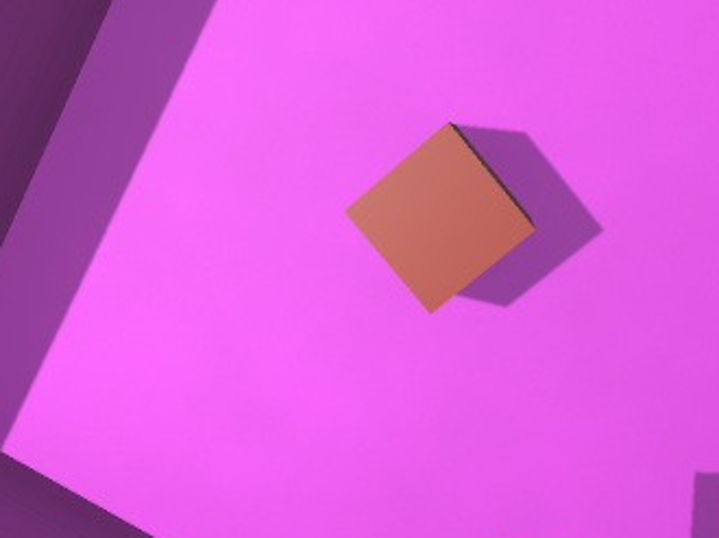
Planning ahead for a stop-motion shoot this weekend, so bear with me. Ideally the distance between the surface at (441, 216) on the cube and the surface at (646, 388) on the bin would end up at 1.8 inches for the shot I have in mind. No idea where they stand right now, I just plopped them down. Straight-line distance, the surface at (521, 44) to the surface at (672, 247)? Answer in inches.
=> 2.5
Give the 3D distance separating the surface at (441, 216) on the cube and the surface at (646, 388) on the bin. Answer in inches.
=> 3
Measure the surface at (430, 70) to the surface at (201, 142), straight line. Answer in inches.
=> 2.4
